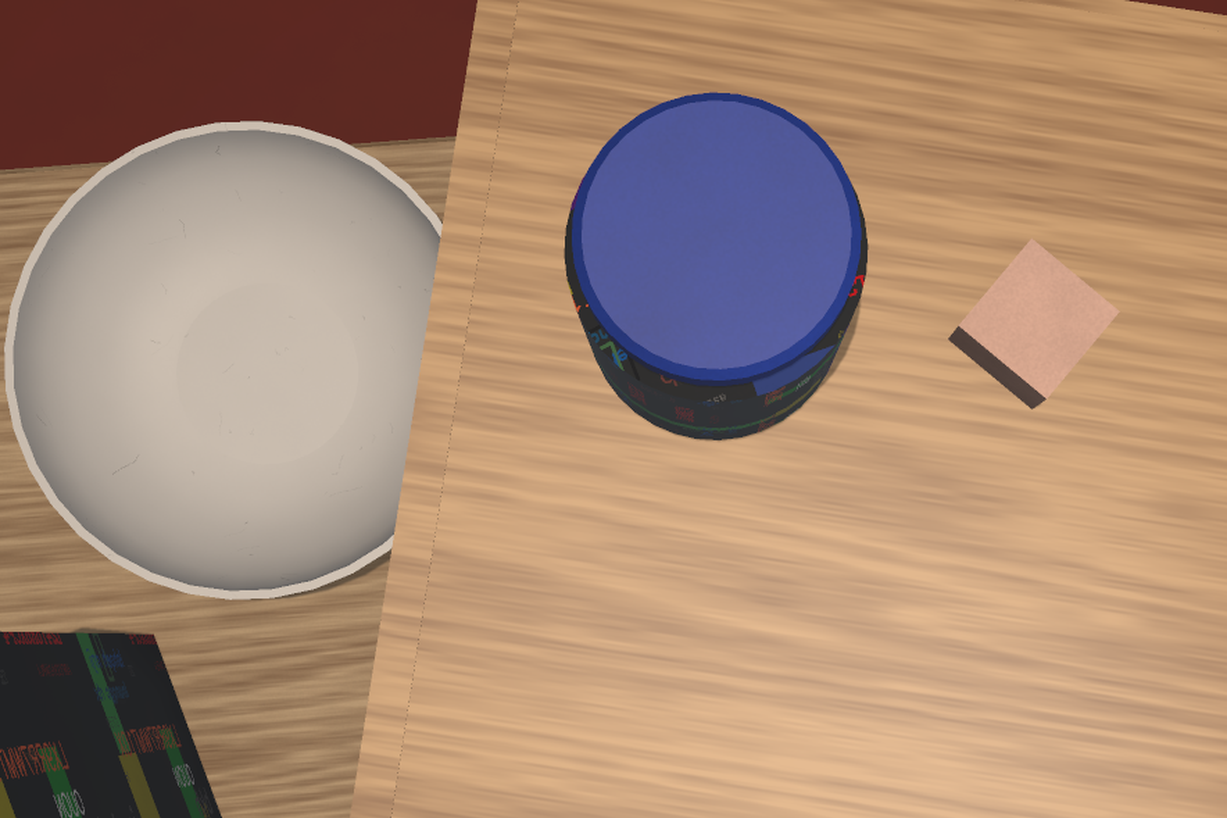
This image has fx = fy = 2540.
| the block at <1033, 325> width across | 2.6 cm |
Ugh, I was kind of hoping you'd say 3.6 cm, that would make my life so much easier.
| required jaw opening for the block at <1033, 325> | 2.6 cm |
